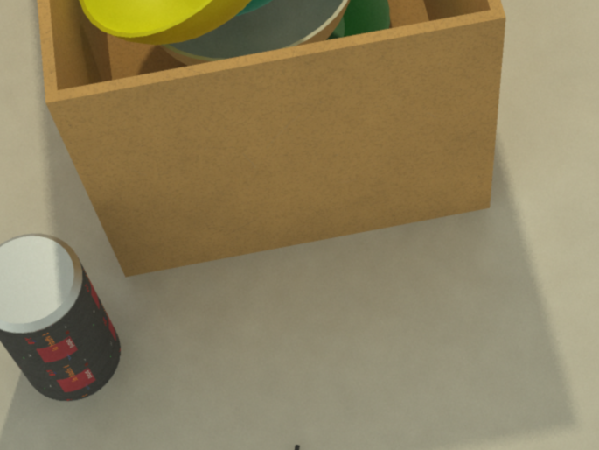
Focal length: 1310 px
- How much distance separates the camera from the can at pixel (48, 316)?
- That's 77.2 centimeters.
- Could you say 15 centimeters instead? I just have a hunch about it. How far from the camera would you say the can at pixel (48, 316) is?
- 77.2 centimeters, roughly.
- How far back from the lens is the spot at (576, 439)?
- Close to 83.4 centimeters.
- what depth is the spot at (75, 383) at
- 84.9 centimeters from the camera.
